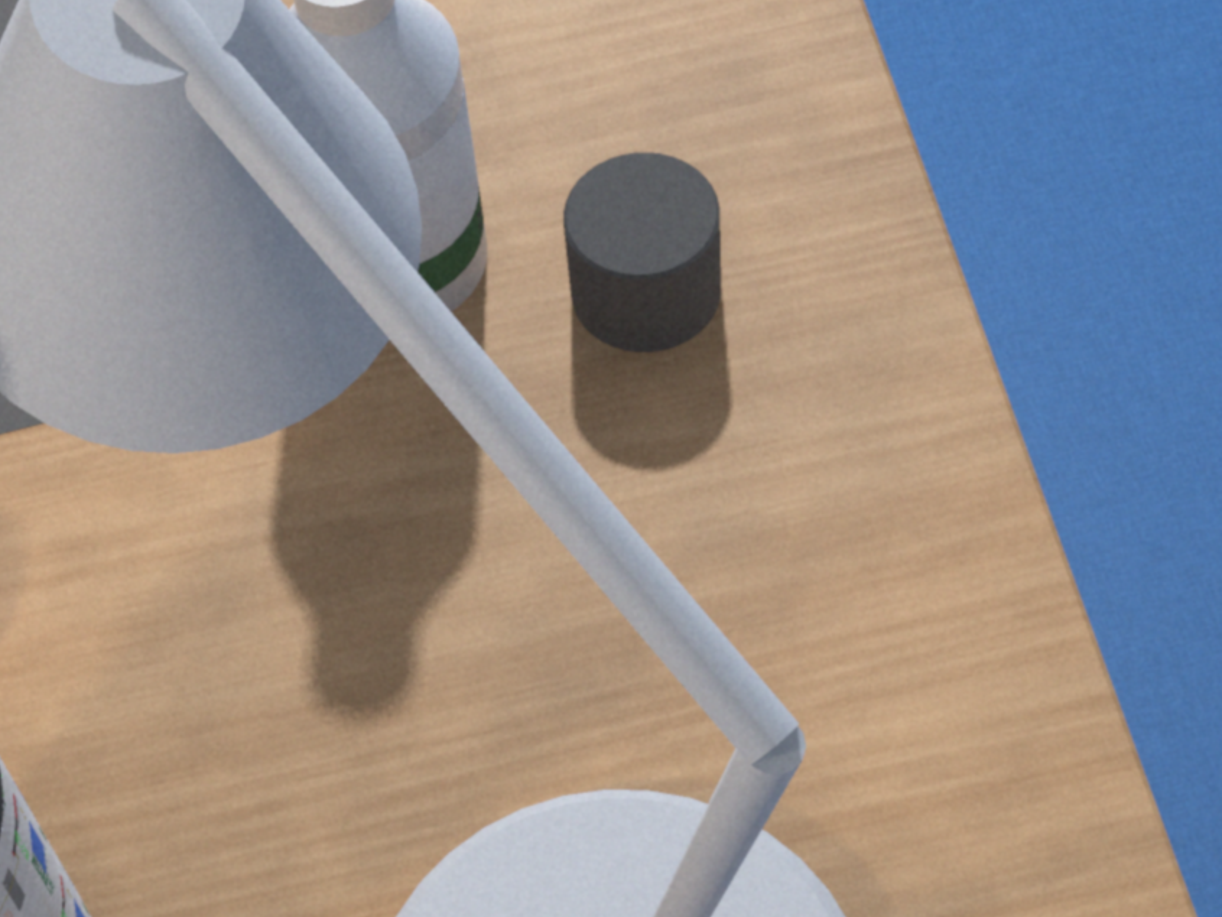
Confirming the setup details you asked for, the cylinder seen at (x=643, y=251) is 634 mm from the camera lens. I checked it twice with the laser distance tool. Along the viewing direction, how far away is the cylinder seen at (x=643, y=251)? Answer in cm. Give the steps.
Depth = 63.4 cm (from the question)
No estimate is needed, so the answer is 63.4 cm.
